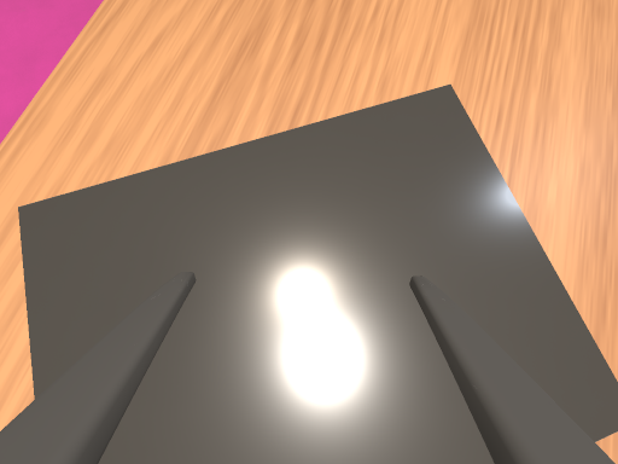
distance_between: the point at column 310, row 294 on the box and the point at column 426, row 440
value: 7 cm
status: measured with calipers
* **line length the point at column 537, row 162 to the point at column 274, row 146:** 16 cm
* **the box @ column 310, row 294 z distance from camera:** 11 cm
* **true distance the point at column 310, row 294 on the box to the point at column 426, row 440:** 7 cm
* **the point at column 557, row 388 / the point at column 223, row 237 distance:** 15 cm
